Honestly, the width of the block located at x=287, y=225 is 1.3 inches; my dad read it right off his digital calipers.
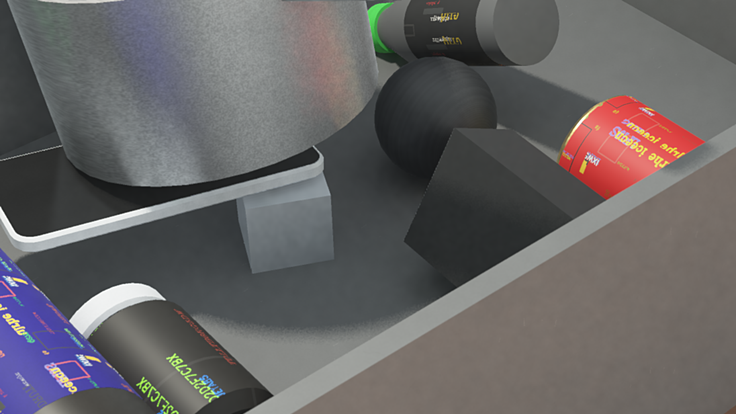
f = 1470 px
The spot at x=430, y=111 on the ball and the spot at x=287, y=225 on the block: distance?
approximately 2.8 inches
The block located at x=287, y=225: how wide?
1.3 inches
